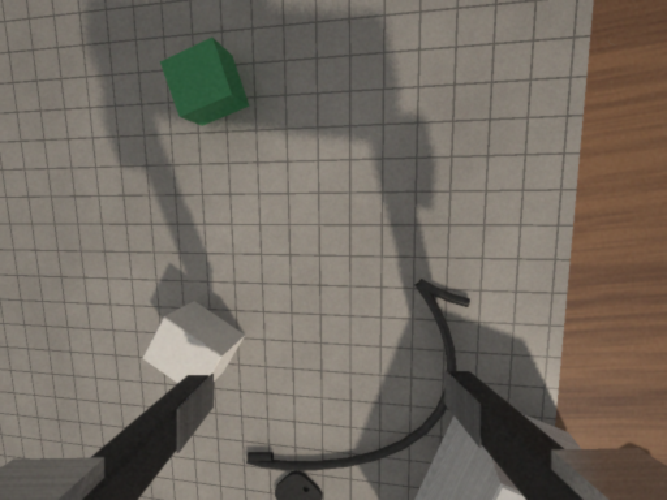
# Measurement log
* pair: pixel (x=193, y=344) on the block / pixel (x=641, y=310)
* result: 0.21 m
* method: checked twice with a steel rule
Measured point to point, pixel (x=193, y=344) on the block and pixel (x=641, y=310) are 0.21 m apart.
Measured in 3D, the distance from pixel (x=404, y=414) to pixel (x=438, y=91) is 0.163 m.
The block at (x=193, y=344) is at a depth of 0.167 m.
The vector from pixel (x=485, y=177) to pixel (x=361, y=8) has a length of 0.097 m.
